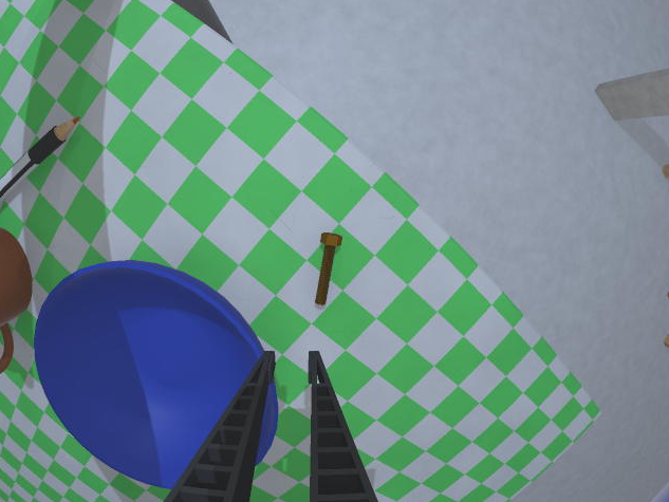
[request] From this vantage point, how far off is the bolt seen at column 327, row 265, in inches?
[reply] 9.6 in
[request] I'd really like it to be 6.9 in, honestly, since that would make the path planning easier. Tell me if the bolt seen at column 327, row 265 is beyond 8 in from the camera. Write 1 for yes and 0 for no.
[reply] 1
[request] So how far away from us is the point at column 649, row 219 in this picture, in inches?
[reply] 51.6 in
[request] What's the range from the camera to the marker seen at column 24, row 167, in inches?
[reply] 8 in
